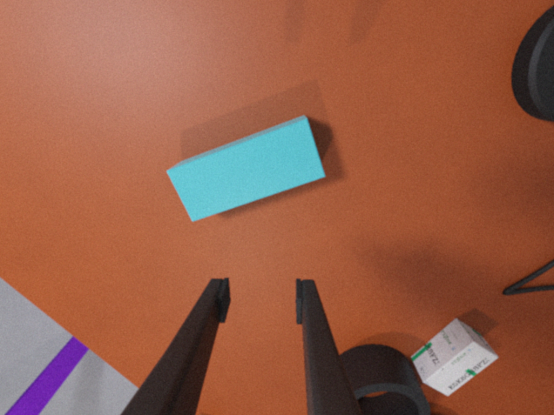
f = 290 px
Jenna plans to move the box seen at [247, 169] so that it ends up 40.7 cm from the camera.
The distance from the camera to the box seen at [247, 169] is 22.1 cm.
